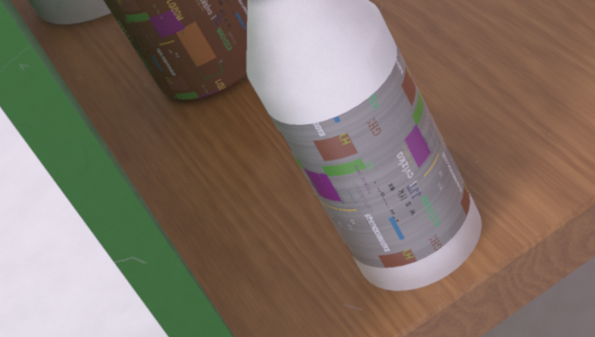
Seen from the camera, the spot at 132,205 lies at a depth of 50.9 centimetres.
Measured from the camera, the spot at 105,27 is 91.9 centimetres away.
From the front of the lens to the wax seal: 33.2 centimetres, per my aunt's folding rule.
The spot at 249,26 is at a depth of 56 centimetres.
